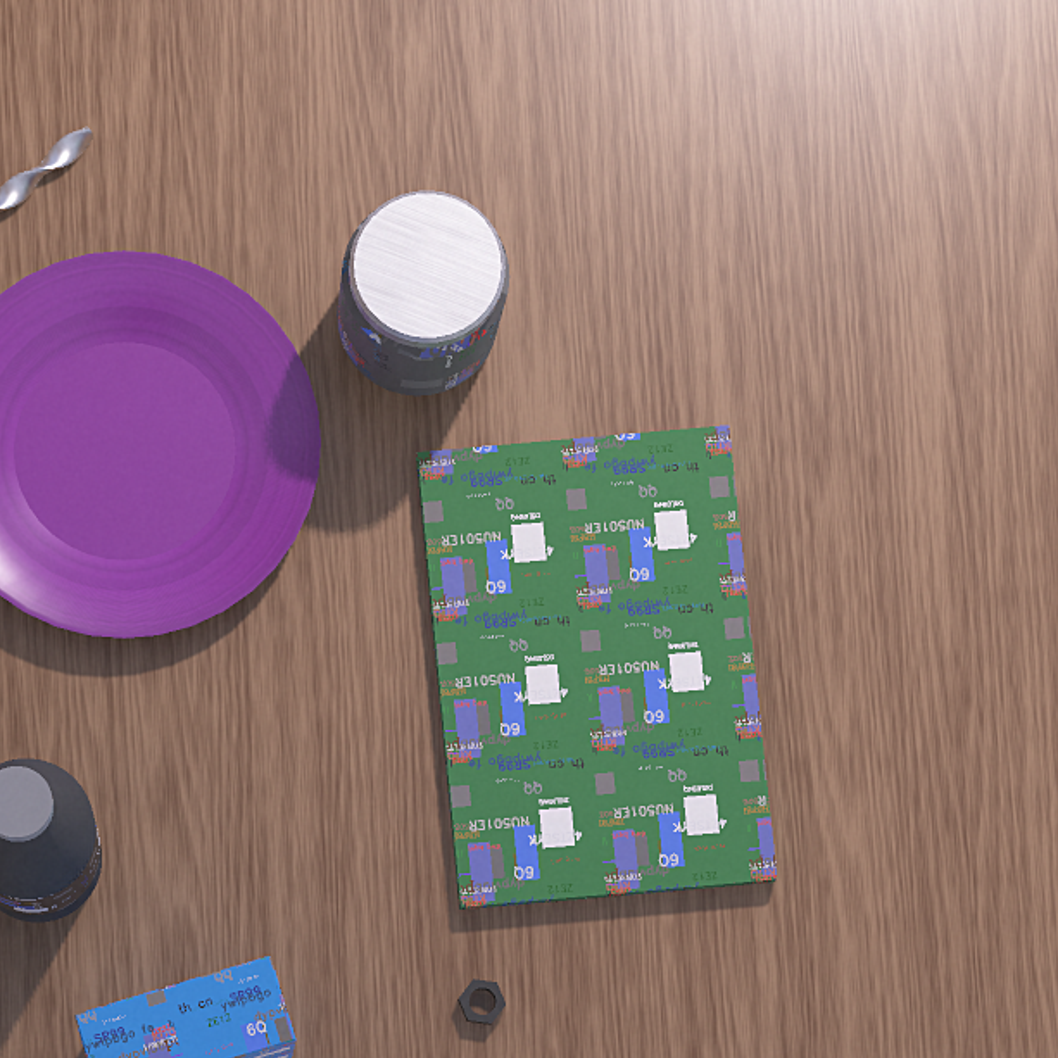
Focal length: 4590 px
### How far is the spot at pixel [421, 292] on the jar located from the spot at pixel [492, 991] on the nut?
0.33 meters

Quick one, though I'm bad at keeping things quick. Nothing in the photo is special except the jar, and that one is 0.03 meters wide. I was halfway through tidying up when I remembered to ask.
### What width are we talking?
0.03 meters

